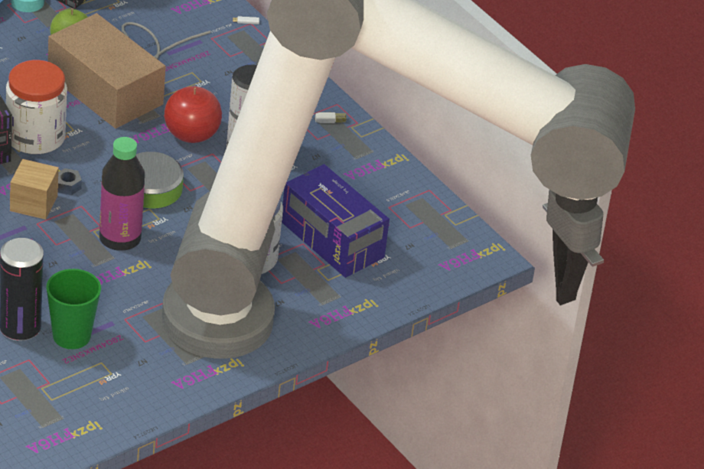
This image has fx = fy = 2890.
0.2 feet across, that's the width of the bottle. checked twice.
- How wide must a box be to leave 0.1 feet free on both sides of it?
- 0.4 feet
